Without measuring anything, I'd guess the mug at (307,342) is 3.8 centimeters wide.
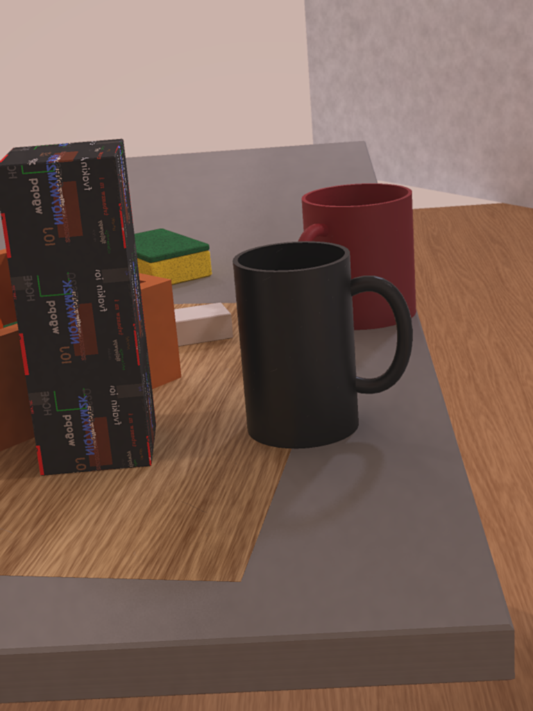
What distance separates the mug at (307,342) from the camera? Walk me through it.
Physical size ≈ 10.7 cm
Endpoints: (240, 350), (412, 335)
Size in pixels = √((412 - 240)² + (350 - 335)²) = 173 px
Focal length ≈ 1180 px
Distance from the camera = focal length × physical size / size in pixels = 1180 × 10.7 / 173 = 73.0 cm
